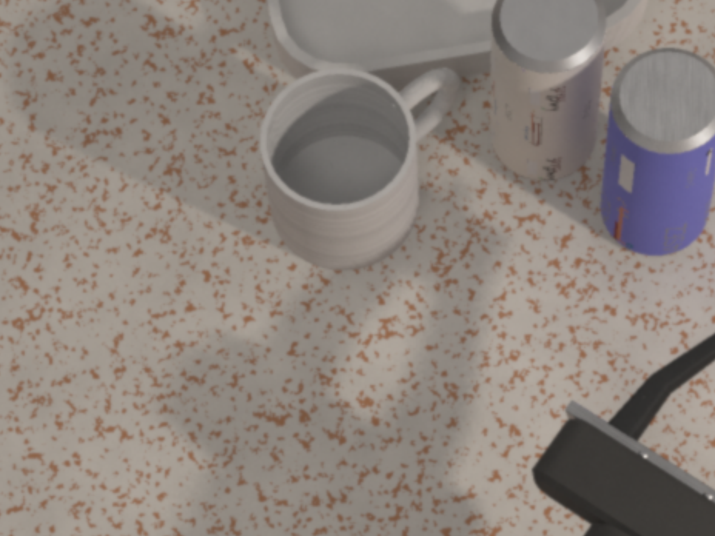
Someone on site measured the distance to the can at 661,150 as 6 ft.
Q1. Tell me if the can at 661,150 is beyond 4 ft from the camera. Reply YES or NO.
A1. YES.

